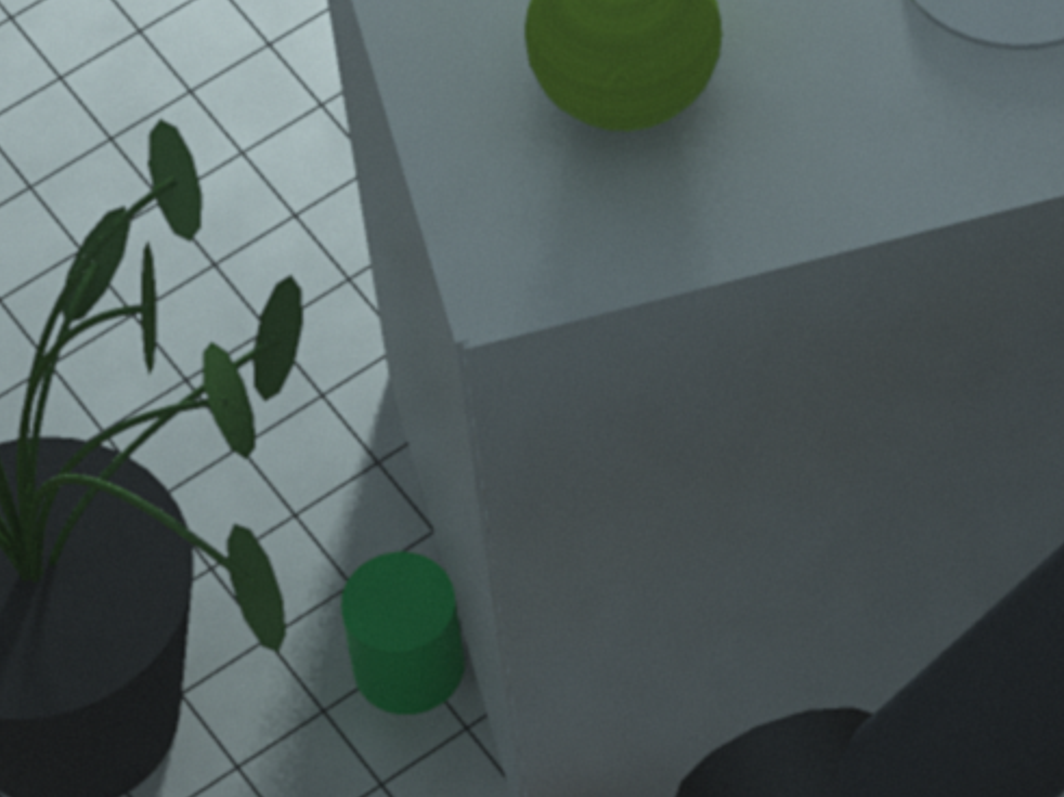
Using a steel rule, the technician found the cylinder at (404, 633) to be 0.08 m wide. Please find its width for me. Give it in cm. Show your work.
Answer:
Real size ~ 8.0 cm (as stated)
No estimate is needed, so the answer is 8.0 cm.
